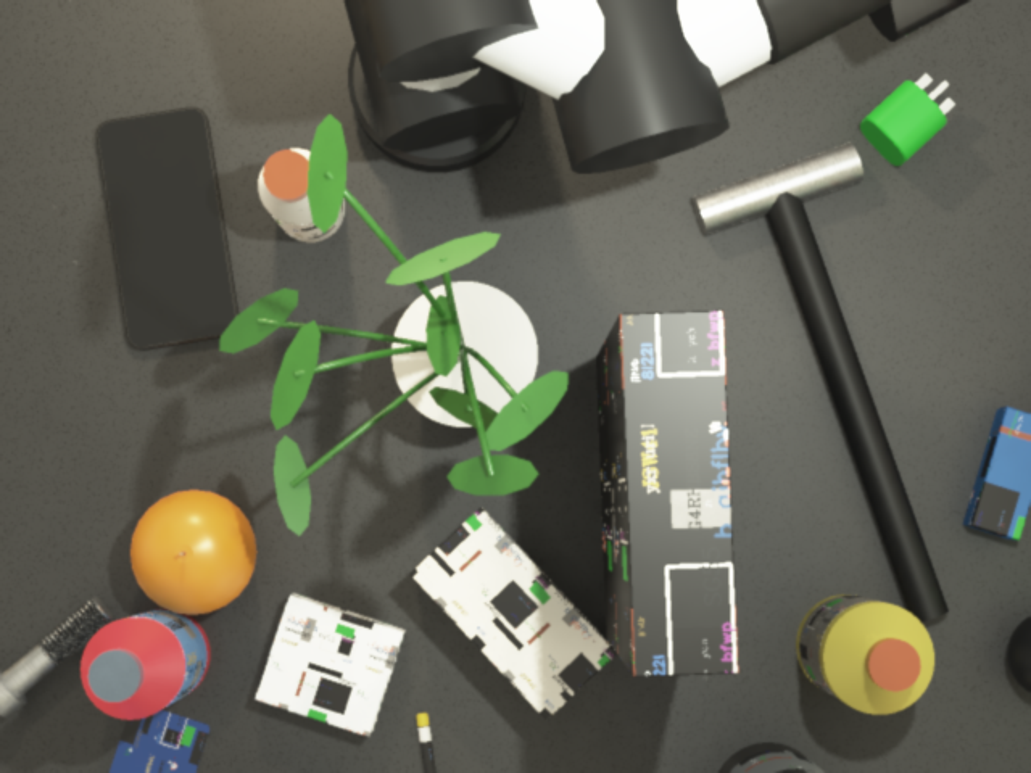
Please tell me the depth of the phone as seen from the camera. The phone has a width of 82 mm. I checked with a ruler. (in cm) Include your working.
True size = 8.2 cm (as stated)
Opposite edges: (111, 237), (222, 220)
Size in pixels = √((222 − 111)² + (237 − 220)²) = 112 px
Focal length ≈ 1950 px
Depth = focal length × true size ÷ size in pixels = 1950 × 8.2 ÷ 112 = 142.8 cm
